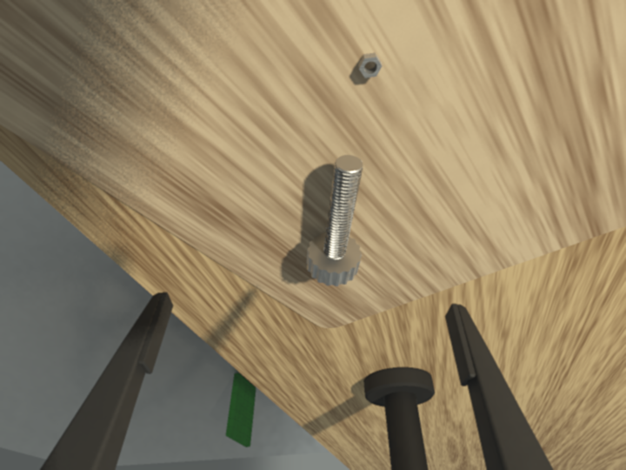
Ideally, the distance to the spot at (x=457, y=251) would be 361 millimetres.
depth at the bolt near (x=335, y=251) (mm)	259
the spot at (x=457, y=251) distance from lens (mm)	299
